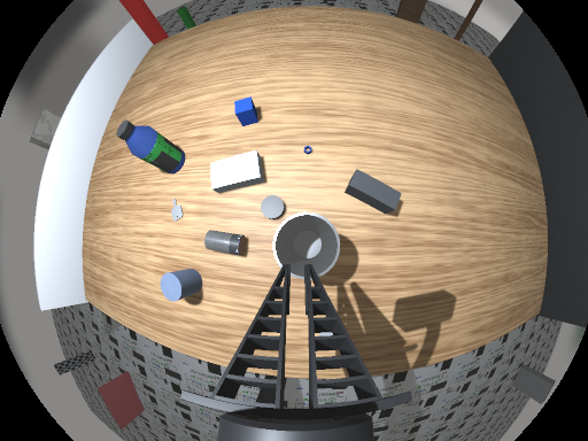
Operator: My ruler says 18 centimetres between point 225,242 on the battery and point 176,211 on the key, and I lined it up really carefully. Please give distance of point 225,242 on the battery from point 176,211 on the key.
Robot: 18 centimetres
